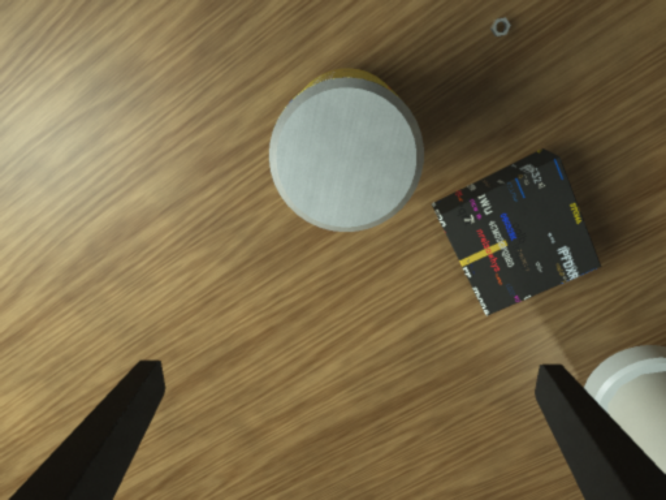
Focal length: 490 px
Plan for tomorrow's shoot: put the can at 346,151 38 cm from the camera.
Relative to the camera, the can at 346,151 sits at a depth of 22.8 cm.
